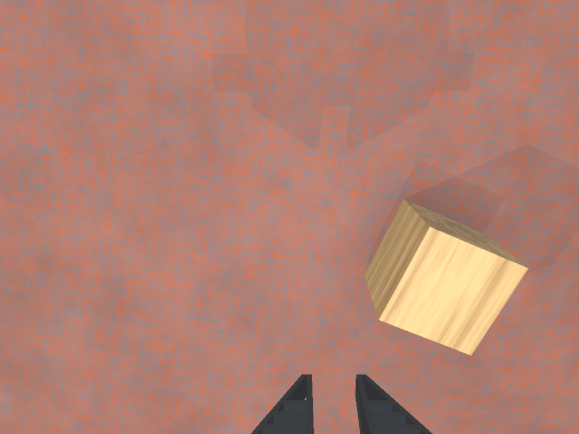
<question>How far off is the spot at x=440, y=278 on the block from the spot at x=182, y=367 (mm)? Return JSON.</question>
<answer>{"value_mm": 202}</answer>
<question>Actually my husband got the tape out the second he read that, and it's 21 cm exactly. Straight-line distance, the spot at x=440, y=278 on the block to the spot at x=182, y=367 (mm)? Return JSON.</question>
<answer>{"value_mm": 210}</answer>
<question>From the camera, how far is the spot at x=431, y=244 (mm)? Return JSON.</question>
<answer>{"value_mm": 219}</answer>
